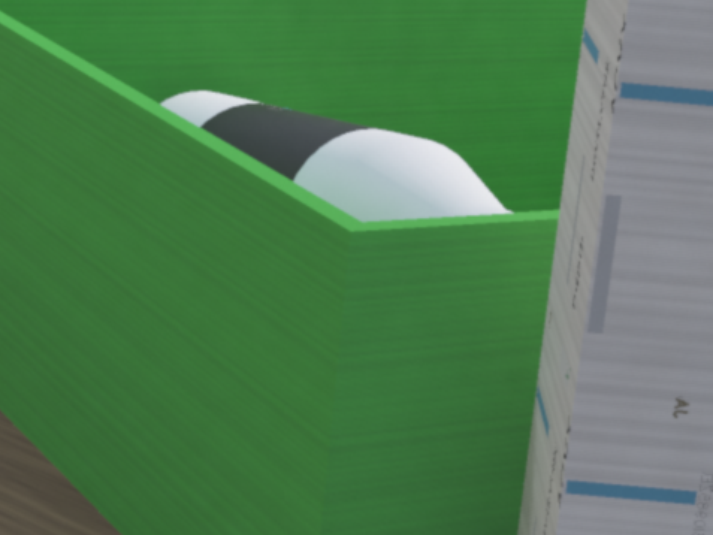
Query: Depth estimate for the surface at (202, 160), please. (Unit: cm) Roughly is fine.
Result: 53 centimeters
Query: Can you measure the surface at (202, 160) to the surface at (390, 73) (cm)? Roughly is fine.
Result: 29 centimeters
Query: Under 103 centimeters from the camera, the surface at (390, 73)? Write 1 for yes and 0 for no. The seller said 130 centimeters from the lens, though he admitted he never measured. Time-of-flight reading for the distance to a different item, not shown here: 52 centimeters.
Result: 1
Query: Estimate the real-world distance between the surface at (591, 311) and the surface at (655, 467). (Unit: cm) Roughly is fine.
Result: 4 centimeters
